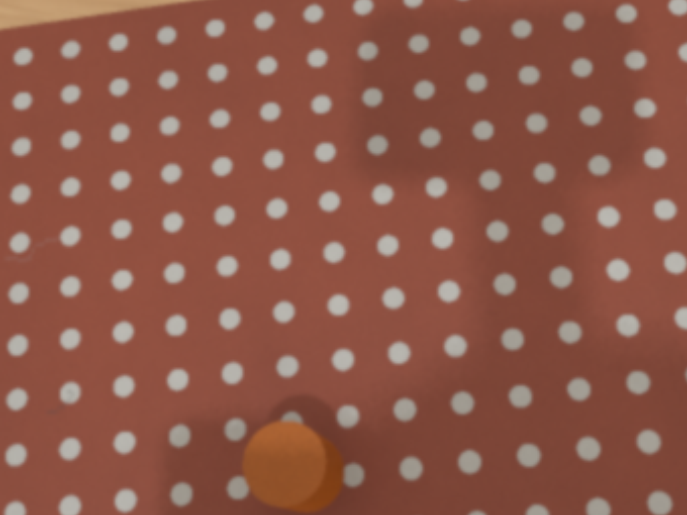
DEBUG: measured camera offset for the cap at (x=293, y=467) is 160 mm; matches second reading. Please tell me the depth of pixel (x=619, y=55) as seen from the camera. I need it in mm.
192 mm.
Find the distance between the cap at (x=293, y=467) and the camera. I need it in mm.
160 mm.
